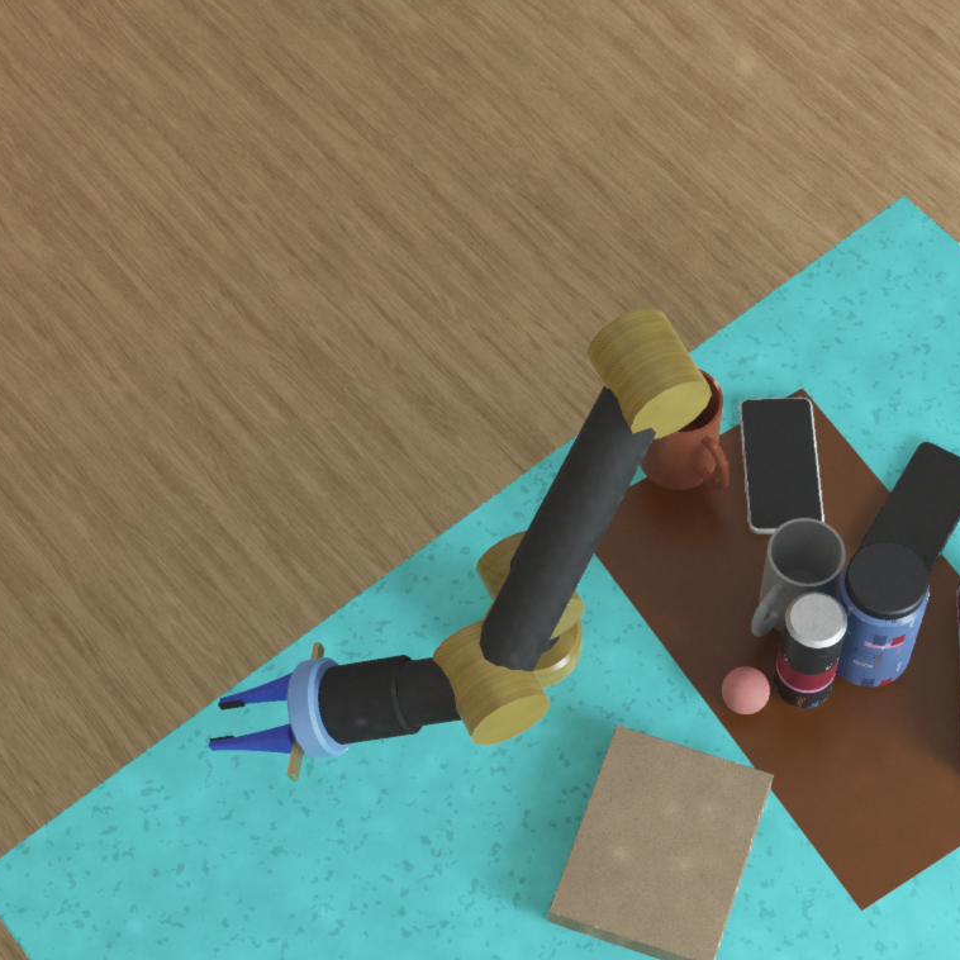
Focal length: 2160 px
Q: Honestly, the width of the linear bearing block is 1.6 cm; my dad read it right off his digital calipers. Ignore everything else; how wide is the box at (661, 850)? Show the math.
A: Distance from the camera ≈ 185.6 cm
Edge pixels: (582, 822), (742, 875)
Apparent size = √((742 - 582)² + (875 - 822)²) = 169 px
True size = distance from the camera × apparent size / focal length = 185.6 × 169 / 2160 = 14.5 cm
